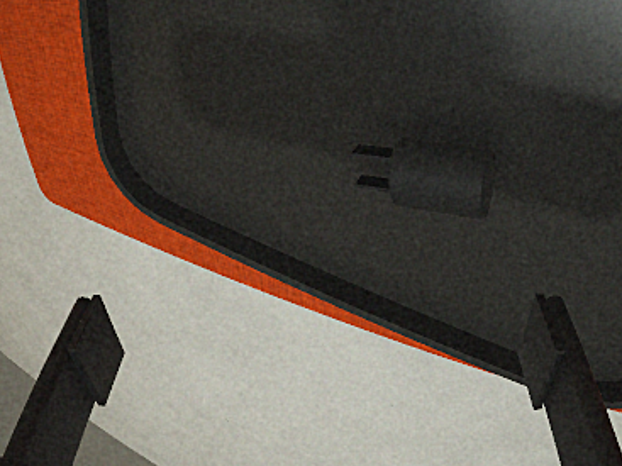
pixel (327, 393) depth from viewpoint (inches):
12.7
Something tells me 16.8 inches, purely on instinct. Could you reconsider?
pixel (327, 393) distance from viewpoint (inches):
12.7
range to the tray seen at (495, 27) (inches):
5.5
